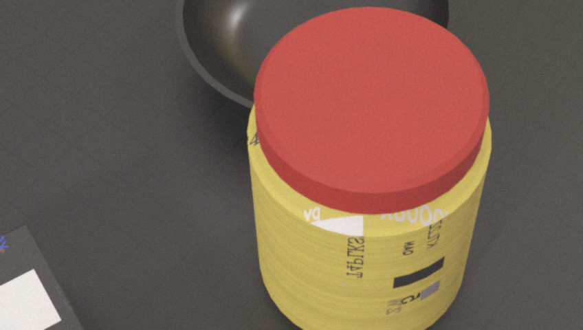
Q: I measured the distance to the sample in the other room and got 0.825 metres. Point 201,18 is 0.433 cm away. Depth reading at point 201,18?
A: Roughly 0.433 metres. The 0.433 cm figure must have the wrong number or unit.
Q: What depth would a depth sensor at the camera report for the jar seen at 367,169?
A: 0.292 metres, roughly.
